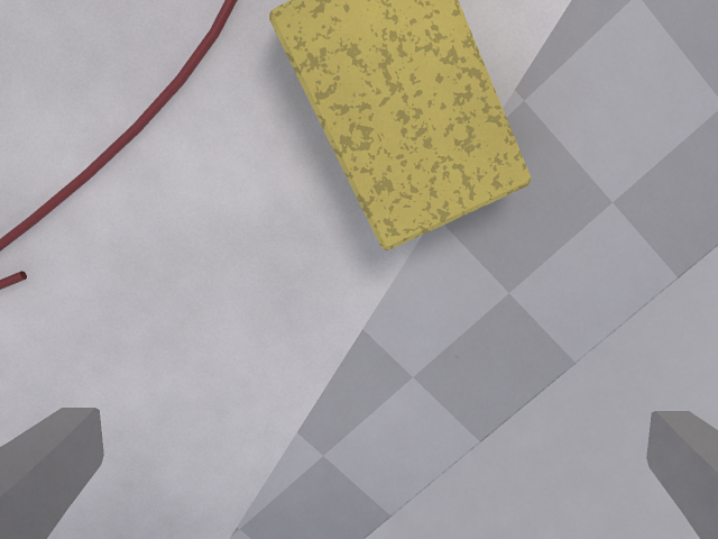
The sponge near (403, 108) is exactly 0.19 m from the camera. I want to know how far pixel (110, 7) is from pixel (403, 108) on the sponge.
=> 0.097 m
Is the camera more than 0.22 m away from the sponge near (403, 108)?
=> no
